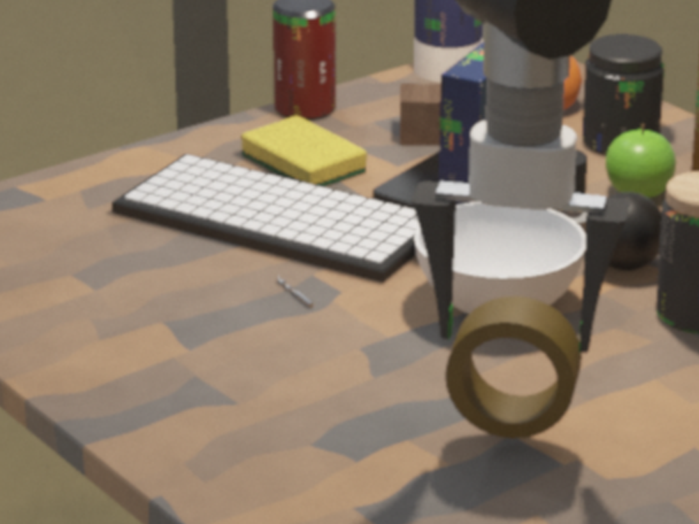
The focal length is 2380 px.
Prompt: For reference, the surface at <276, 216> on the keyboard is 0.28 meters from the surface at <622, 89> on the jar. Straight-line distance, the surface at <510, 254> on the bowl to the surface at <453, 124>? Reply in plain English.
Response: 0.09 meters

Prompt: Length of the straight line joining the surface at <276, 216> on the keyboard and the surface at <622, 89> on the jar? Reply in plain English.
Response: It comes to 0.28 meters.

